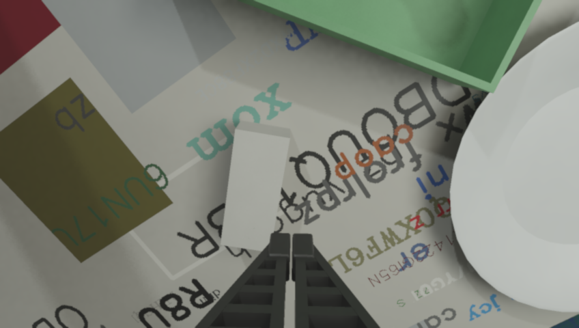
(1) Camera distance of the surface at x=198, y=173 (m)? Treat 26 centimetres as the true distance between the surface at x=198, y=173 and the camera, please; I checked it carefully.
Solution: 0.26 metres
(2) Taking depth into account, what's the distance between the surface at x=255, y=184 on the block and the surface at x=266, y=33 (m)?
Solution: approx. 0.096 metres
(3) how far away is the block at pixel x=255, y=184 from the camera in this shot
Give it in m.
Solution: approx. 0.233 metres
